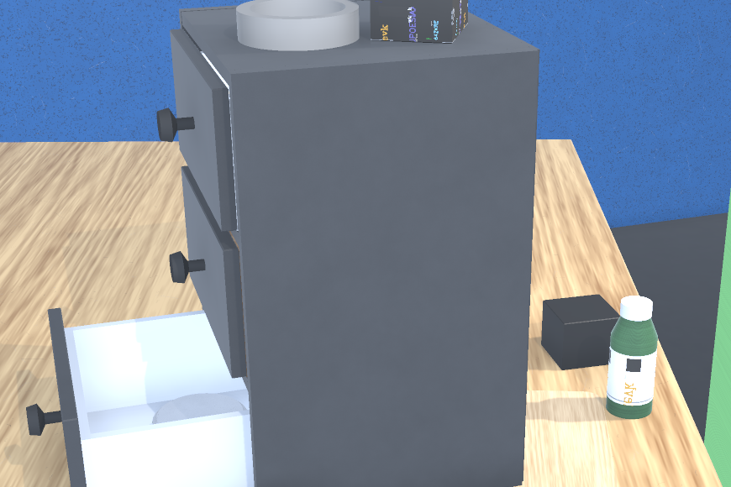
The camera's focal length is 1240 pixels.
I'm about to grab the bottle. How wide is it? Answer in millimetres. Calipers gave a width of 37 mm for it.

37

